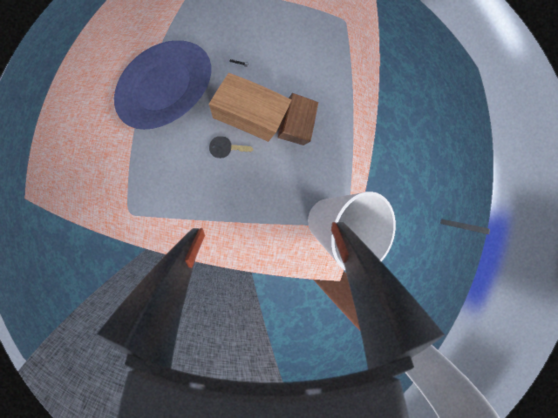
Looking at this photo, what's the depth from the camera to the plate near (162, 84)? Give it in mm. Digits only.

184

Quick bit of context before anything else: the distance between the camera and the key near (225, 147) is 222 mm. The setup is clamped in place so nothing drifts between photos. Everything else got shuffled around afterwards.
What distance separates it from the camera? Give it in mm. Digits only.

222

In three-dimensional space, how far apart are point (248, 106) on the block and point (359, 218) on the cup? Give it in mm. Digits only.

194

